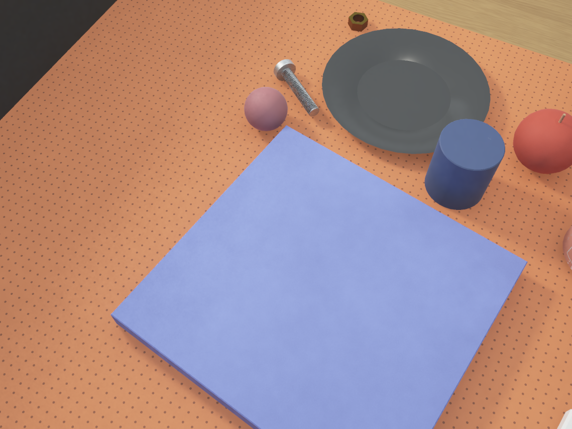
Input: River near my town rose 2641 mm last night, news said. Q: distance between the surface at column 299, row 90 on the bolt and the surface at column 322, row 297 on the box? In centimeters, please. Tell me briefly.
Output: It comes to 22.8 cm.
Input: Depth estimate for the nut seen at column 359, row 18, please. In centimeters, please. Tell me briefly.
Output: About 67.1 cm from the camera.
